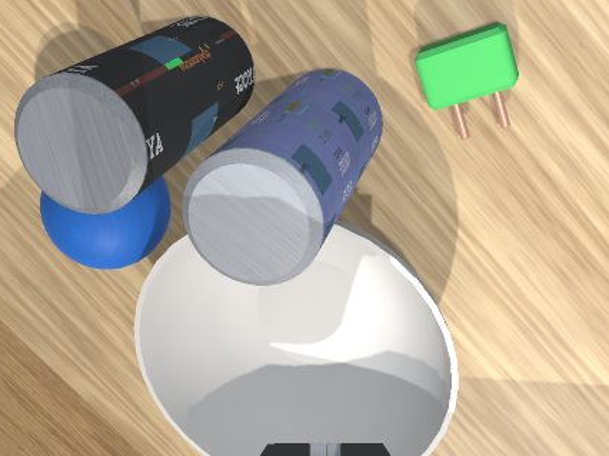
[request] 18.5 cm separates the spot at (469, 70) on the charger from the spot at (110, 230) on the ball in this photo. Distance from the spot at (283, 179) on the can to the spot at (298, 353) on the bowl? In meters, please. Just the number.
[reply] 0.208
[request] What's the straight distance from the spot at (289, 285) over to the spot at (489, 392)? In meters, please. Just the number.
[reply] 0.129
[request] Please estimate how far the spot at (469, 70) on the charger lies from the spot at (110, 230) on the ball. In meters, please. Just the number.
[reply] 0.185
